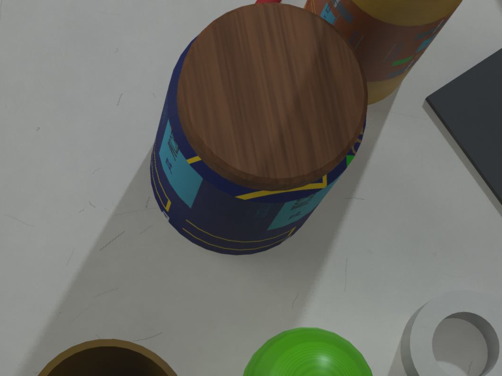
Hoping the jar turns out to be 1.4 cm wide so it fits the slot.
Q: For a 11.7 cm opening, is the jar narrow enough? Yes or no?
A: Yes.
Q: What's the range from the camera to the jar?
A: 57.6 cm.
